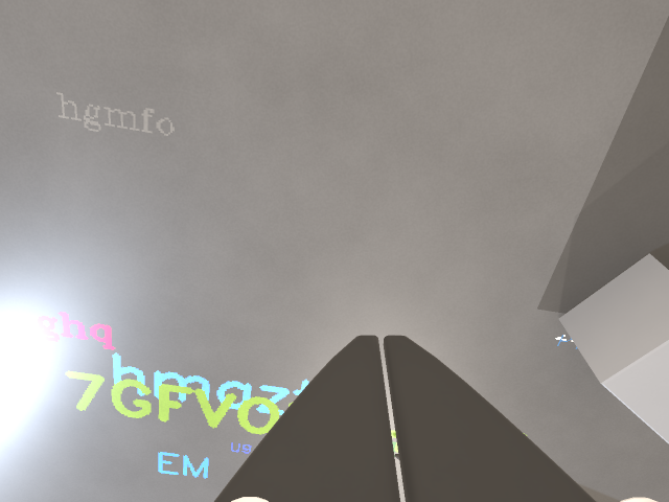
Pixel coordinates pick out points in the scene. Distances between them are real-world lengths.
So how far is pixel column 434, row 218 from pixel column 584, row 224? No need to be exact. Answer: A string stretched from pixel column 434, row 218 to pixel column 584, row 224 would measure 2 inches.
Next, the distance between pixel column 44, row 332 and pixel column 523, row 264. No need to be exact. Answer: Measured point to point, pixel column 44, row 332 and pixel column 523, row 264 are 7 inches apart.
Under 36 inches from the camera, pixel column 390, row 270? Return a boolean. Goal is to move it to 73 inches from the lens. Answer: true
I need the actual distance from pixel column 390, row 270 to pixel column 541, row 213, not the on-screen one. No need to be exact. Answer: As the crow flies, pixel column 390, row 270 to pixel column 541, row 213 is 2 inches.
